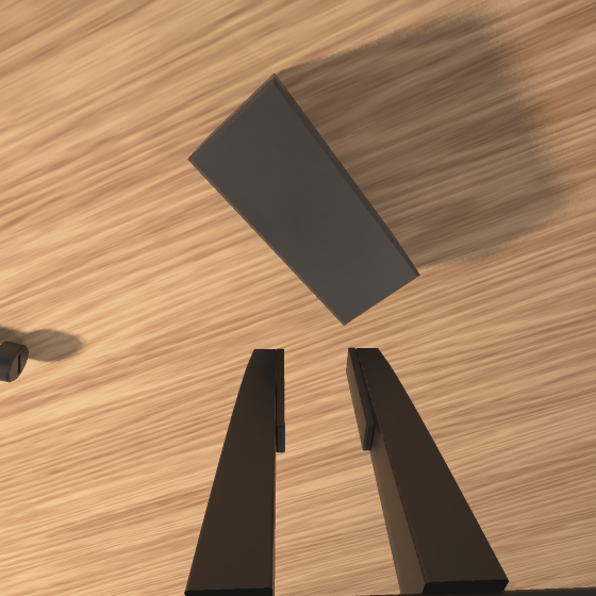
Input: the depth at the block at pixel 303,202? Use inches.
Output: about 5.1 in
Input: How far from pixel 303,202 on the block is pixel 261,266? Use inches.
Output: about 2.3 in
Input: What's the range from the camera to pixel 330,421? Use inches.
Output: about 9.5 in
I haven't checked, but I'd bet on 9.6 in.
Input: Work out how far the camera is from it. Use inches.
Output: about 9.5 in
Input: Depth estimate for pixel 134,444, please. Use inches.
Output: about 9.6 in
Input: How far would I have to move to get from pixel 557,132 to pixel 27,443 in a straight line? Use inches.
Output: about 12.6 in
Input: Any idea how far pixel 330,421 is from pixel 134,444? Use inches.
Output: about 4.8 in
